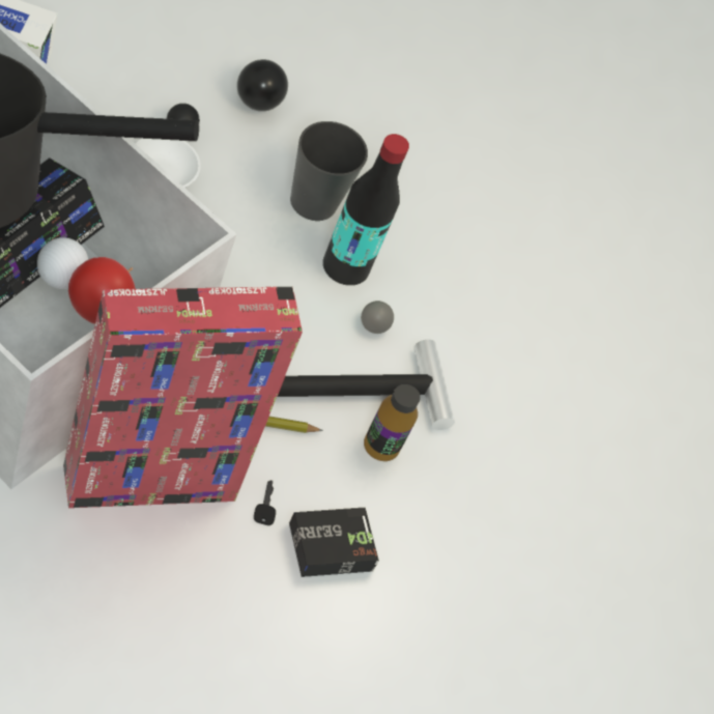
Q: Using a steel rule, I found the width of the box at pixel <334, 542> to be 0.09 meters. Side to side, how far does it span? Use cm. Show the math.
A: Actual span ~ 9.0 cm (as stated)
So the width is 9.0 cm.
